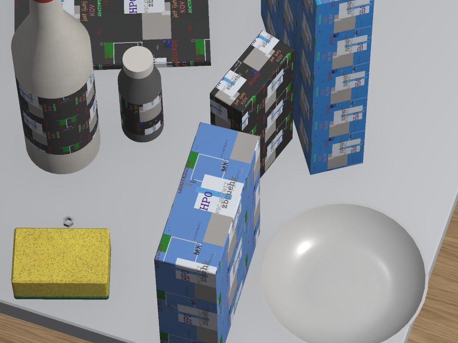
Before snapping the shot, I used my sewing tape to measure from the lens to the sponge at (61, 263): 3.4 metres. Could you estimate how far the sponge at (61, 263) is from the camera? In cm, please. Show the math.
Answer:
Depth ≈ 340.0 cm (your figure)
No estimate is needed, so the answer is 340.0 cm.
